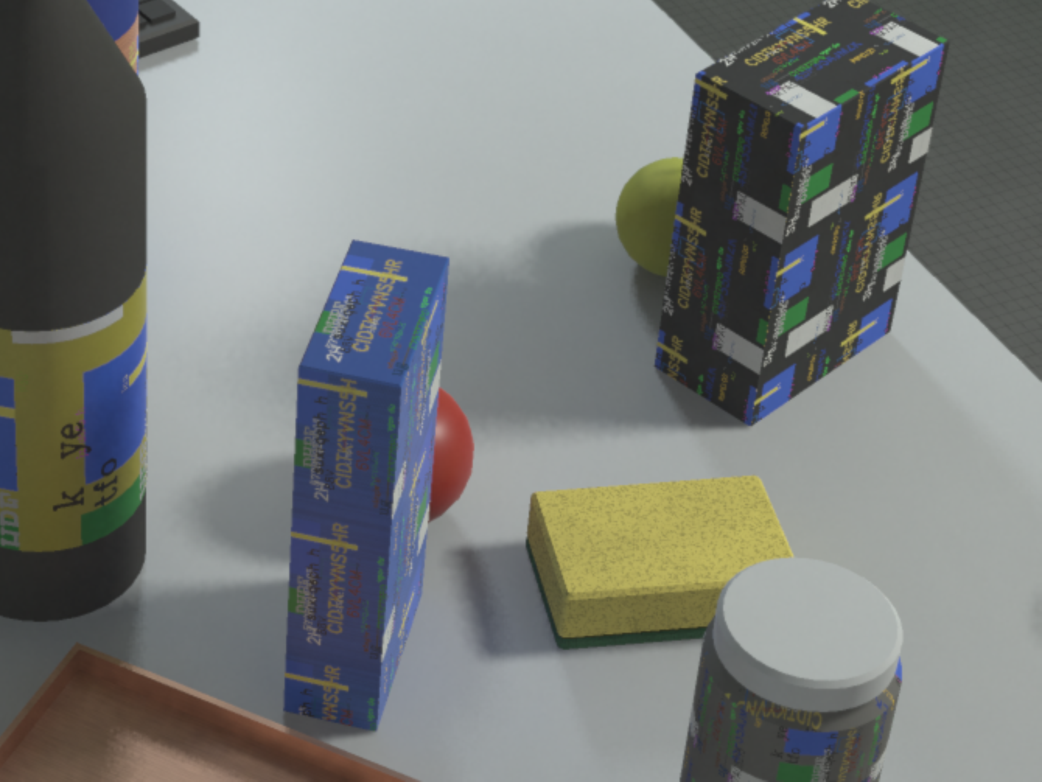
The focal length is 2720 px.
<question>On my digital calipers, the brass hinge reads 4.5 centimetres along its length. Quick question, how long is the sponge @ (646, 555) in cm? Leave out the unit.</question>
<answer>10.7</answer>
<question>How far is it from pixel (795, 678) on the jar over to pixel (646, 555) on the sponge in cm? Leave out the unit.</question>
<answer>21.2</answer>
